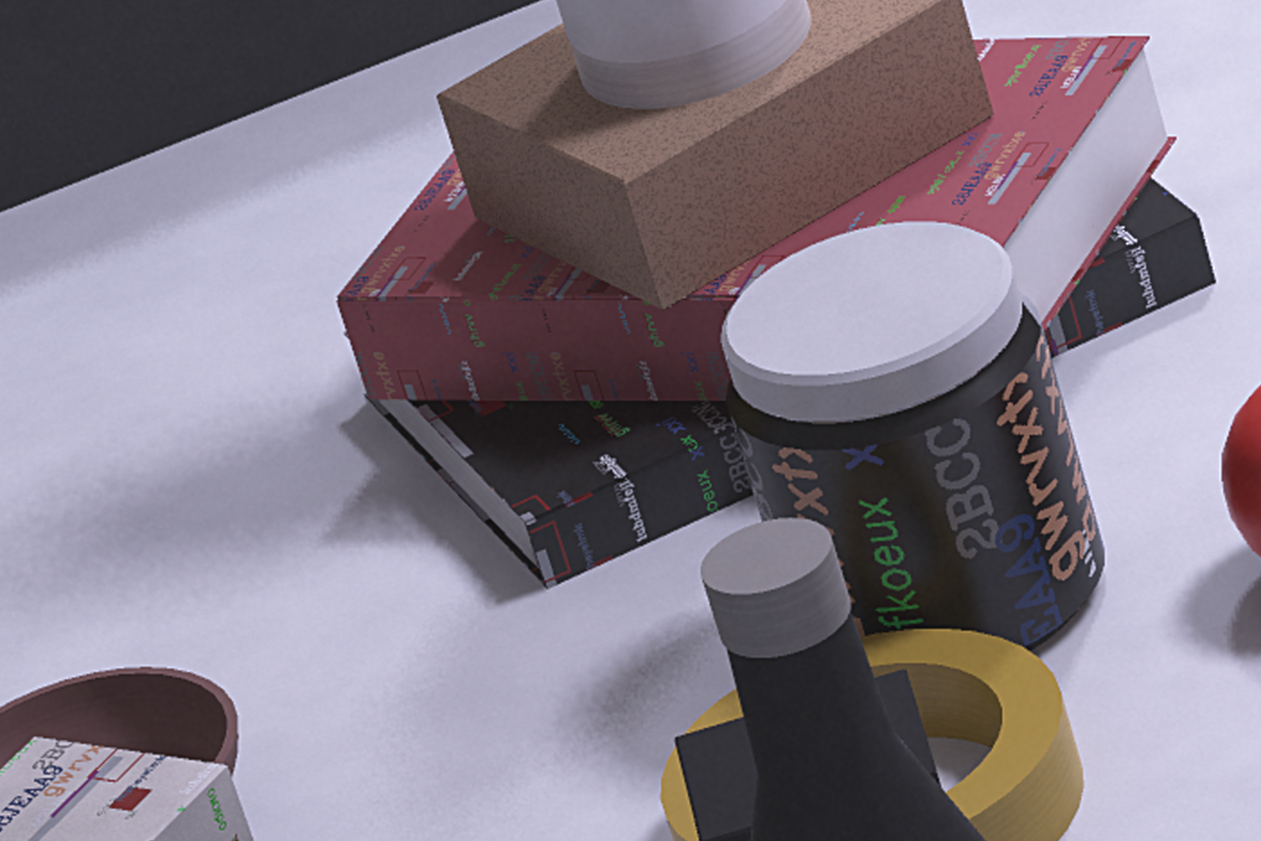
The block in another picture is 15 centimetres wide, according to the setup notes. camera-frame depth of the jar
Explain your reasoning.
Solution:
Actual size ≈ 8.5 cm
Opposite edges: (753, 493), (1064, 406)
Apparent size = √((1064 − 753)² + (493 − 406)²) = 323 px
Focal length ≈ 8280 px
Depth = focal length × actual size / apparent size = 8280 × 8.5 / 323 = 217.9 cm
